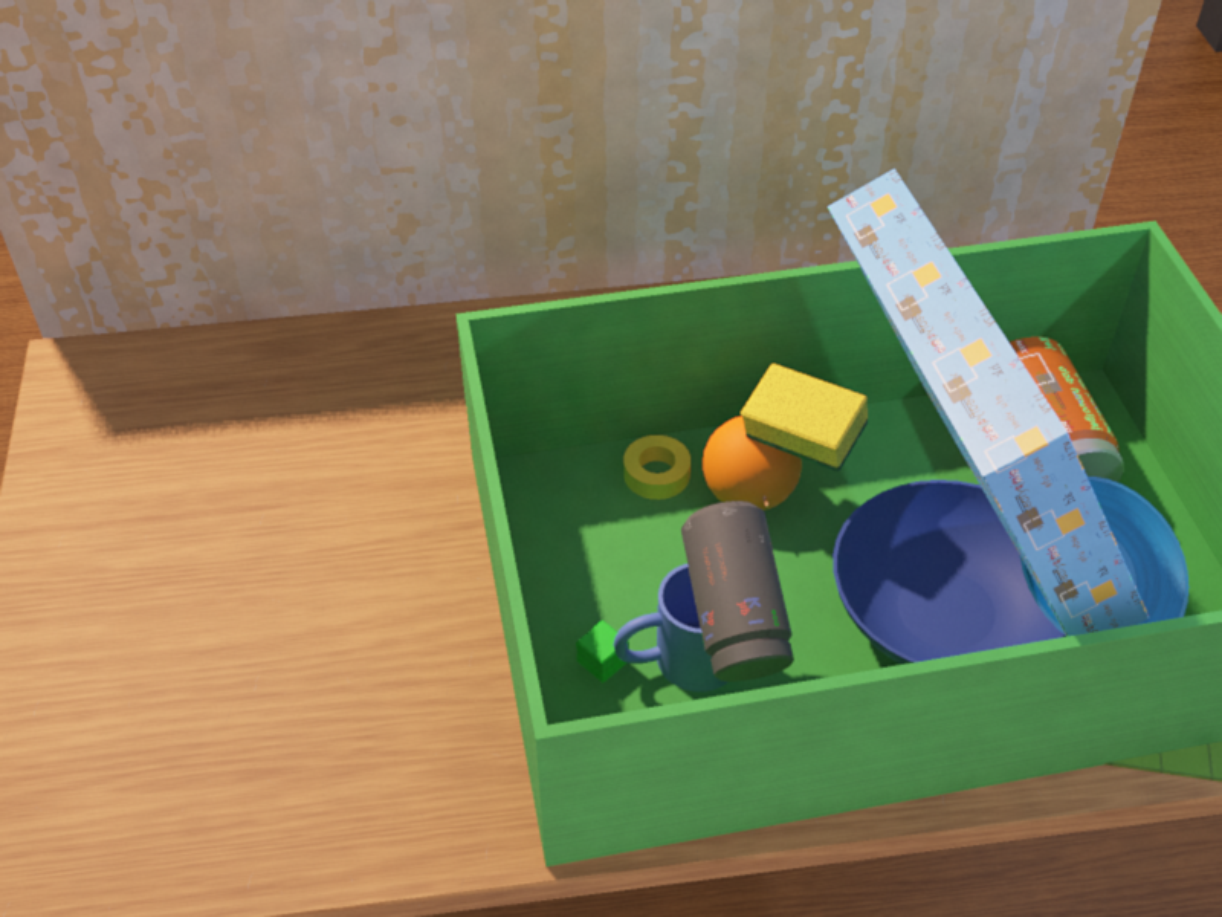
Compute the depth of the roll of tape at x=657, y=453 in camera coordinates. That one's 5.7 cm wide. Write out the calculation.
Physical span ~ 5.7 cm (your figure)
Endpoints: (623, 467), (689, 467)
Apparent span = 689 - 623 = 66 px
Focal length ~ 1470 px
Depth = focal length * physical span / apparent span = 1470 * 5.7 / 66 = 127.0 cm
